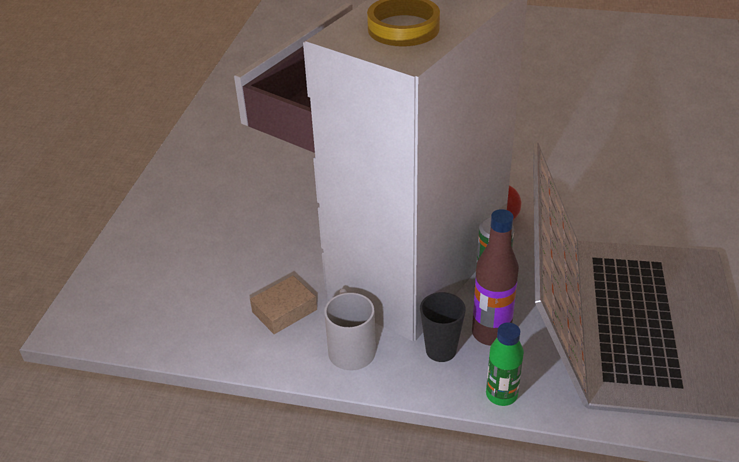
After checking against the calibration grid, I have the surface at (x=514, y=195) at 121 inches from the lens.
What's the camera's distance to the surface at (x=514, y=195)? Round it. 121 inches
